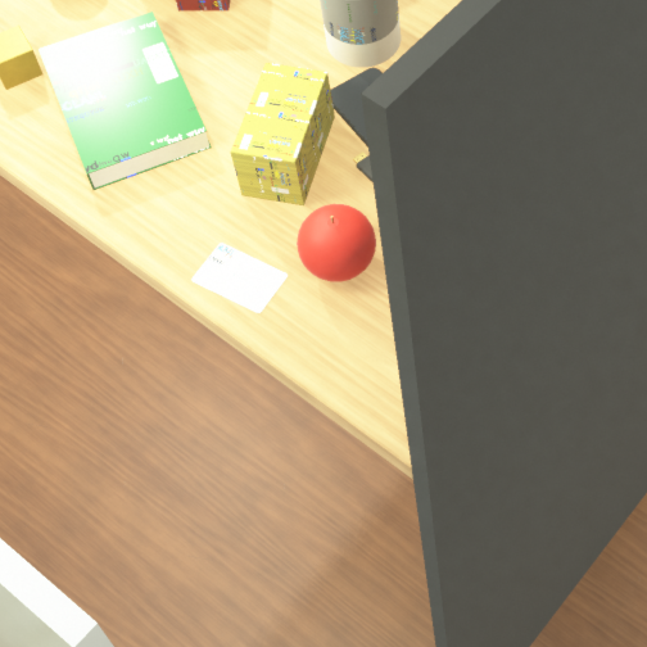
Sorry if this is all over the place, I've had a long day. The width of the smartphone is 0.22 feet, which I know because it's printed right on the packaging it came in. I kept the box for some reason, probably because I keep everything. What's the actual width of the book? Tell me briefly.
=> Maybe 0.4 feet.
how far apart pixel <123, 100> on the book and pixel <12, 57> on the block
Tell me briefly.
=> Looks like 0.5 feet.
